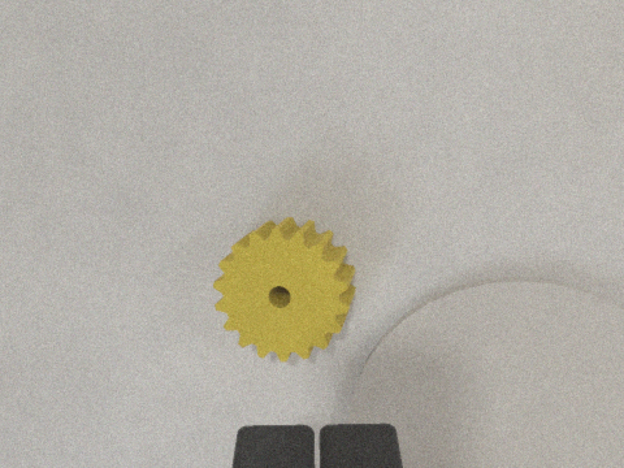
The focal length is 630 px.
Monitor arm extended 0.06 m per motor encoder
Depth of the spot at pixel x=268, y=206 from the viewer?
~0.16 m
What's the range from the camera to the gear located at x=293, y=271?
~0.15 m
